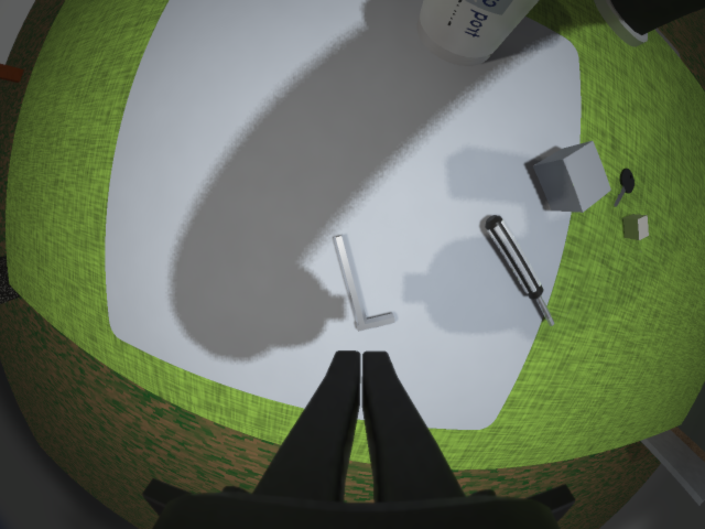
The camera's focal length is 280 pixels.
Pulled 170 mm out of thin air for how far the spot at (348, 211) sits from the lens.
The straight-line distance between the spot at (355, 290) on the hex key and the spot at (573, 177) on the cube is 180 mm.
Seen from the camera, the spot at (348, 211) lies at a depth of 196 mm.
